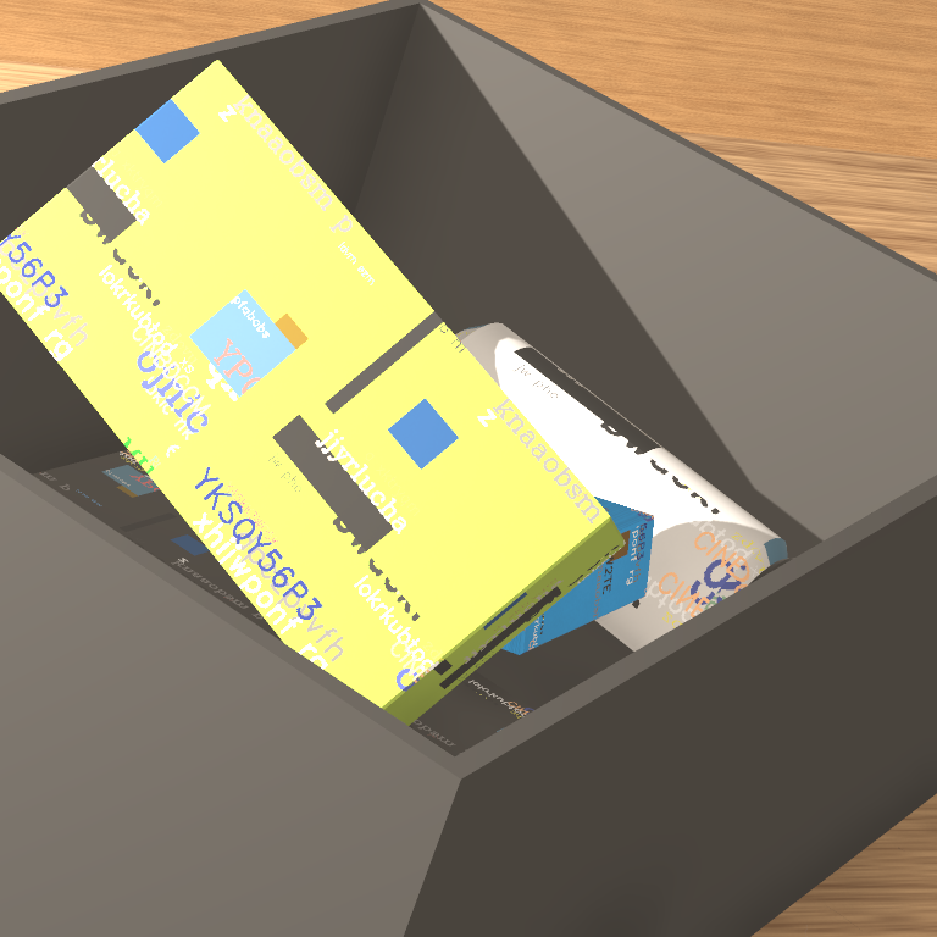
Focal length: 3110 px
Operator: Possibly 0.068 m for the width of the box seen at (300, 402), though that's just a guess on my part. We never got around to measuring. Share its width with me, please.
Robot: 0.092 m.
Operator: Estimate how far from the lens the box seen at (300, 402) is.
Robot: 0.883 m.
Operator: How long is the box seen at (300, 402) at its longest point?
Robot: 0.185 m.
